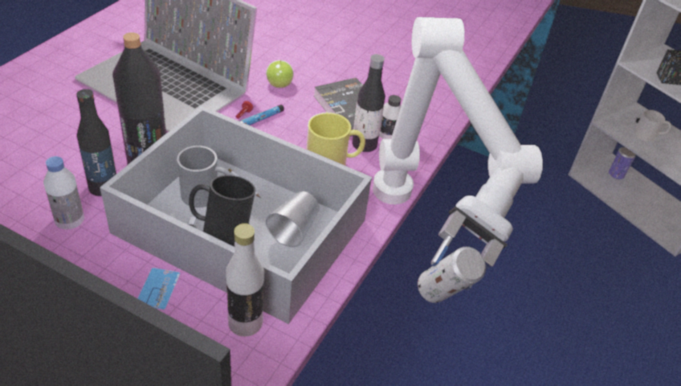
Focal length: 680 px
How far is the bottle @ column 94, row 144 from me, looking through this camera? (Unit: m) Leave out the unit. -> 1.277
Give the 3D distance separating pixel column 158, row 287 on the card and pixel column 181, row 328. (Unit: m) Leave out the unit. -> 0.449
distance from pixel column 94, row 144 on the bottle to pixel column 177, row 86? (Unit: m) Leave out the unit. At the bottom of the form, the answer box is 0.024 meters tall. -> 0.407
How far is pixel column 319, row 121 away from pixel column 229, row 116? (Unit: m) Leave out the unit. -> 0.255
